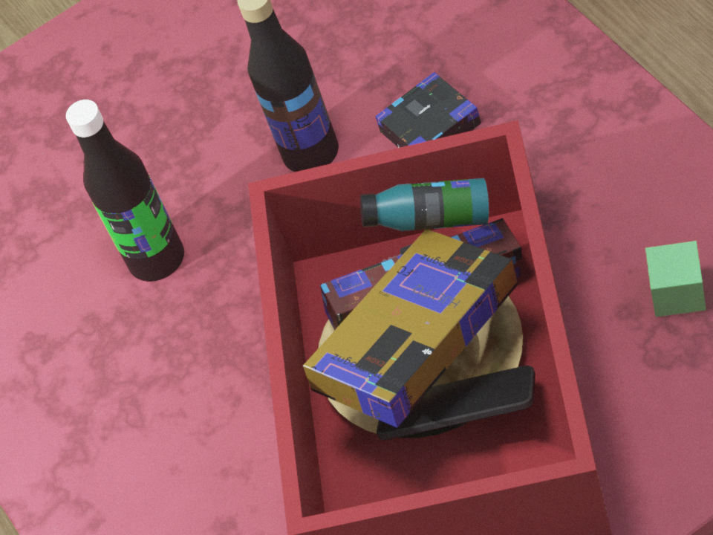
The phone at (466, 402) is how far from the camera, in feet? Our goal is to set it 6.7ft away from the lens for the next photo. 5.8ft
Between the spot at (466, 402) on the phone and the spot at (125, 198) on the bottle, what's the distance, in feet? 1.3ft
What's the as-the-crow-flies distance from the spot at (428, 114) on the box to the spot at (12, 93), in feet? 1.6ft
